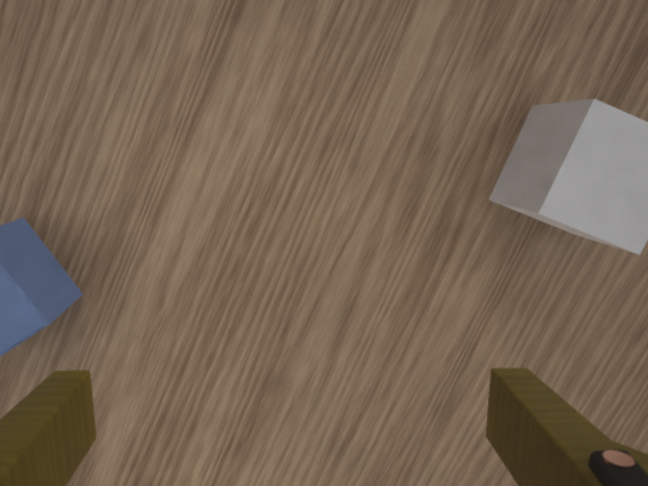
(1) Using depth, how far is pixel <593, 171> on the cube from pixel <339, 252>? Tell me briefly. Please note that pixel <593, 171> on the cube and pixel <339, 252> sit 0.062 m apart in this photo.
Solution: It's 0.062 m.
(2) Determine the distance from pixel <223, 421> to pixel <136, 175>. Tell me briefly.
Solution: It comes to 0.073 m.
